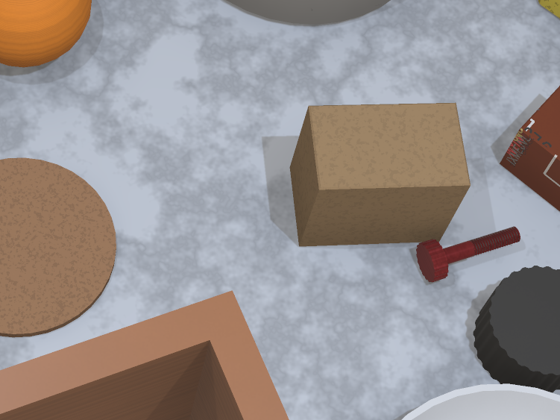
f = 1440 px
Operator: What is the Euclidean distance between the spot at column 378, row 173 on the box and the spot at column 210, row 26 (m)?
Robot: 0.144
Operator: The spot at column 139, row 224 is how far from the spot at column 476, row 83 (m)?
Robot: 0.19
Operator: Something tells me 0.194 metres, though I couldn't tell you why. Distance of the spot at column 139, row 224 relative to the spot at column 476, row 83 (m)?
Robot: 0.19
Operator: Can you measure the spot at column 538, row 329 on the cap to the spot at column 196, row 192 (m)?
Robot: 0.171
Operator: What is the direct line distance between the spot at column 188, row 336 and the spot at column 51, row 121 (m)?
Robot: 0.297
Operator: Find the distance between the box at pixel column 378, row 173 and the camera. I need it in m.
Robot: 0.631
